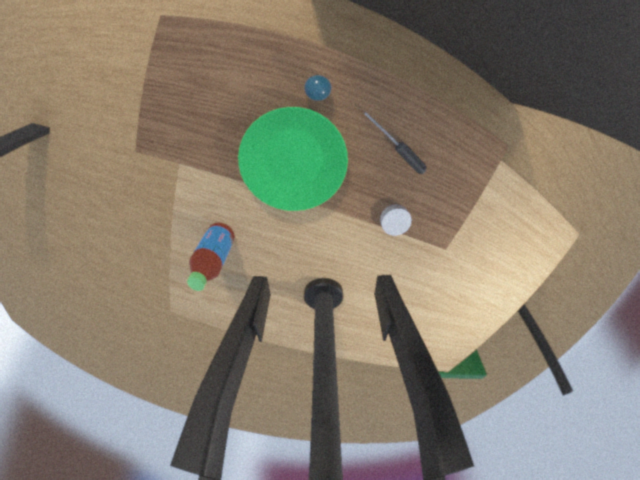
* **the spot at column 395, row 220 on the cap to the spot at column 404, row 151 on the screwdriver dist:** 131 millimetres
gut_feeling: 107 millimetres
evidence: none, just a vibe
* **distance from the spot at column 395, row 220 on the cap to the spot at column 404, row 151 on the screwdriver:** 131 millimetres
